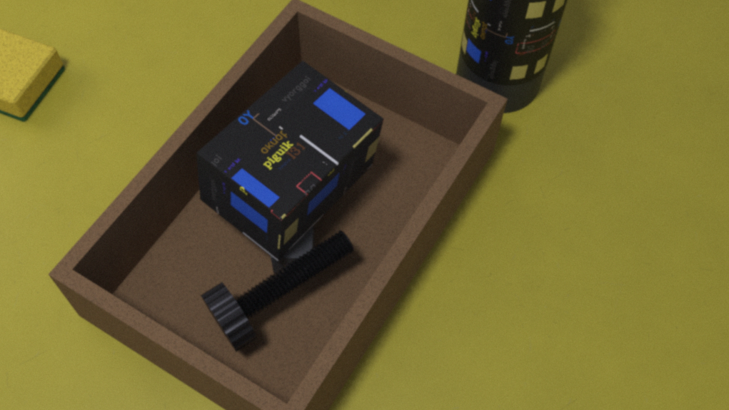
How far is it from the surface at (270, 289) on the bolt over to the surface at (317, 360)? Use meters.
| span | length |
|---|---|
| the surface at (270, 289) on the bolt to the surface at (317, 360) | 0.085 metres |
0.085 meters
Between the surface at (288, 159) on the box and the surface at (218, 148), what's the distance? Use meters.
About 0.052 meters
